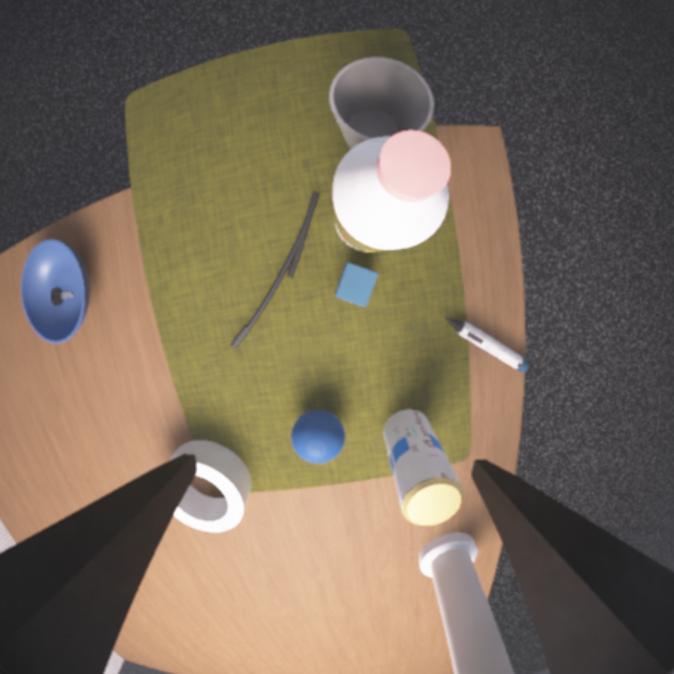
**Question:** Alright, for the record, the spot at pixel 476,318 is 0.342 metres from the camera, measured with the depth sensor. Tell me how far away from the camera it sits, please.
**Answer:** 0.342 metres

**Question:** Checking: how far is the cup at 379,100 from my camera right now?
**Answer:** 0.27 metres

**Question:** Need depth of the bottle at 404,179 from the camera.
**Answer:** 0.125 metres

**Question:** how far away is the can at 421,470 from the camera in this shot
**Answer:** 0.252 metres

